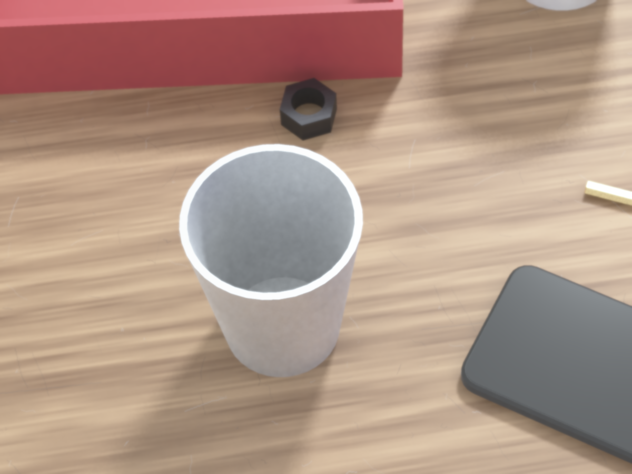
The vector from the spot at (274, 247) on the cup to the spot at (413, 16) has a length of 17.2 cm.
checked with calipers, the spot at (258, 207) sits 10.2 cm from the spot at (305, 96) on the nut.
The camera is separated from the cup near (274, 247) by 69 cm.
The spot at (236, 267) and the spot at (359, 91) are 12.2 cm apart.
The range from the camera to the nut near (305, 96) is 75.3 cm.
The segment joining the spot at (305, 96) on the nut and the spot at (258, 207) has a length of 10.2 cm.
